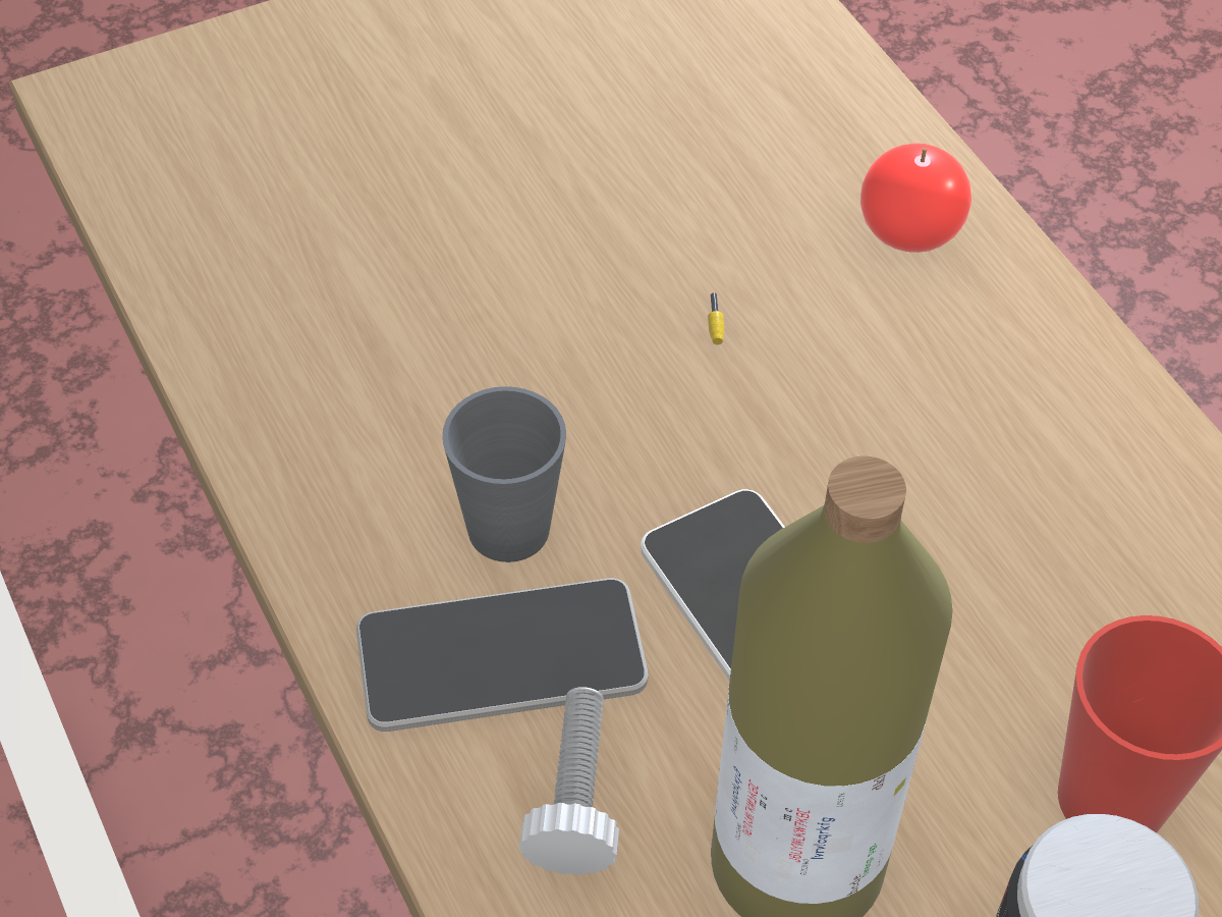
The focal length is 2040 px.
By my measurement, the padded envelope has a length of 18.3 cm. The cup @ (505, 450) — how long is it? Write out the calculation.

Distance ≈ 111.7 cm
Opposite edges: (491, 388), (536, 551)
Apparent span = √((536 − 491)² + (551 − 388)²) = 169 px
Physical span = distance × apparent span ÷ focal length = 111.7 × 169 ÷ 2040 = 9.3 cm
